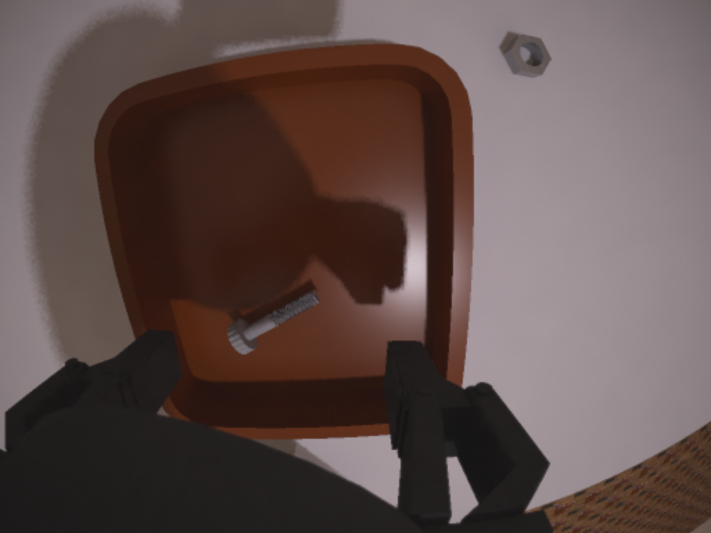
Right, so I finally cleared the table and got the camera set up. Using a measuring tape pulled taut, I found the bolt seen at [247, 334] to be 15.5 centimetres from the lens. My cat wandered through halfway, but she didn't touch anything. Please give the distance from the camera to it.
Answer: 15.5 centimetres
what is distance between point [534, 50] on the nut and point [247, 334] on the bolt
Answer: Approx. 18.1 centimetres
